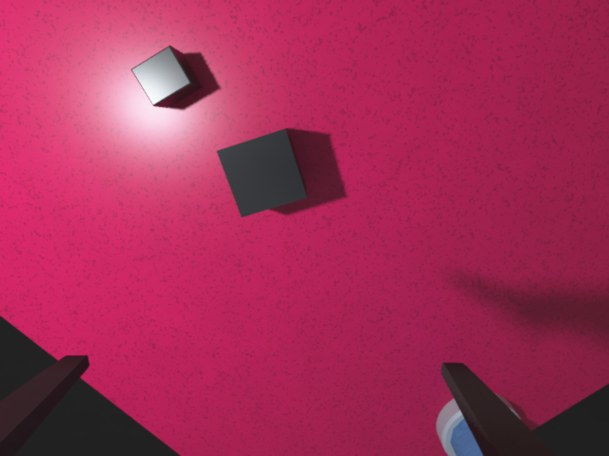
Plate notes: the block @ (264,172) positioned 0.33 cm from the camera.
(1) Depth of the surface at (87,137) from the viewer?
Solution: 31.3 cm
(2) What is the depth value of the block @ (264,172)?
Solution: That 0.33 cm doesn't fit this picture. I'd estimate 26.8 cm.
